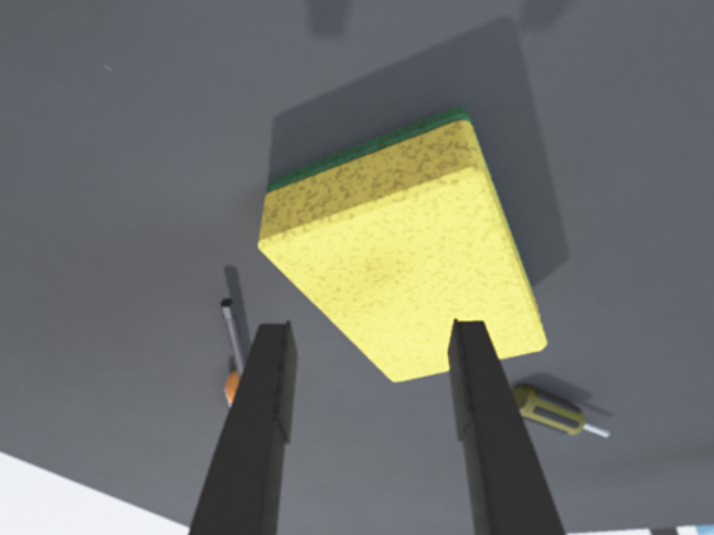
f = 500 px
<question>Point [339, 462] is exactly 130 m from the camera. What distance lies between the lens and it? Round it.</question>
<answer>Roughly 0.44 m. The 130 m figure must have the wrong number or unit.</answer>
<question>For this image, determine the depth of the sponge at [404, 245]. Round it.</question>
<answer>Approximately 0.16 m.</answer>
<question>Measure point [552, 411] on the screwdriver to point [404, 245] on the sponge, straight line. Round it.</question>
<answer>Approximately 0.21 m.</answer>
